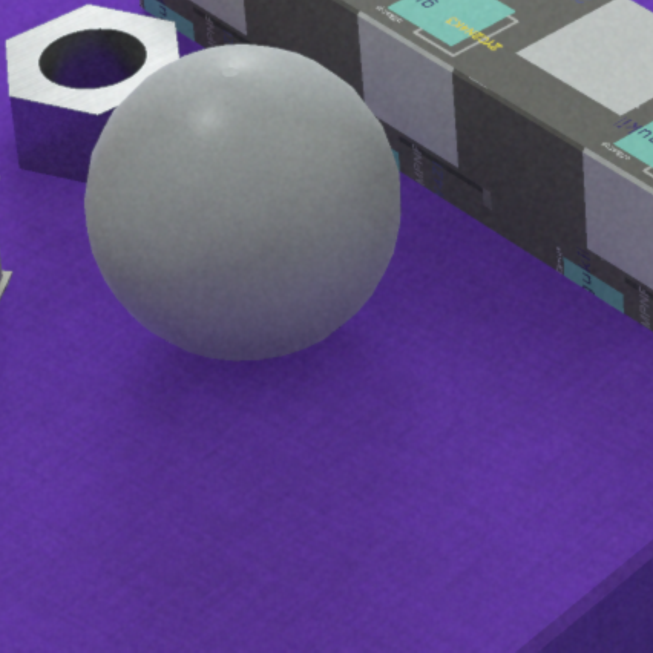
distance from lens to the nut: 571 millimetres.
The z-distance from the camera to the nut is 571 millimetres.
